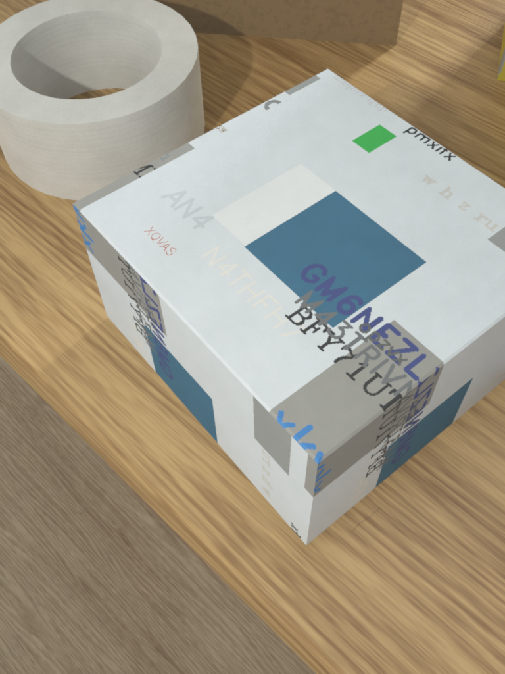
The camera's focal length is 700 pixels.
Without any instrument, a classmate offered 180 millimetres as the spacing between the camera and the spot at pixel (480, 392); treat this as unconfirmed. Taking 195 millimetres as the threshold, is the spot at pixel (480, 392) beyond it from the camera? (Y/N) Y
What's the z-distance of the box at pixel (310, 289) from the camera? That's 234 millimetres.
